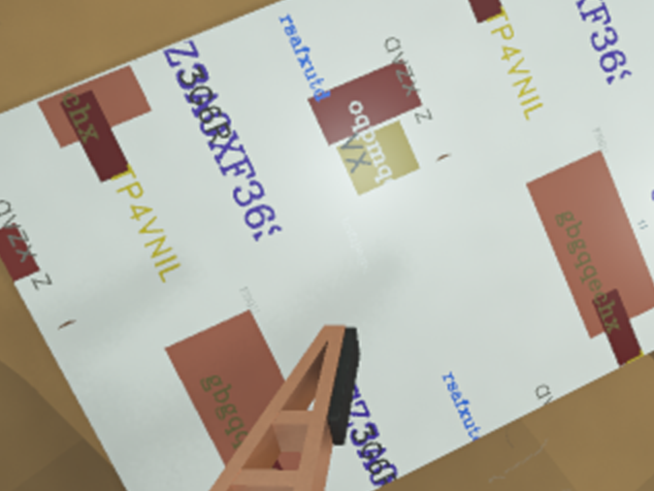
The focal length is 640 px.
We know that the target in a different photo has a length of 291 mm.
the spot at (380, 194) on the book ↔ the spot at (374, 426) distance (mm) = 76
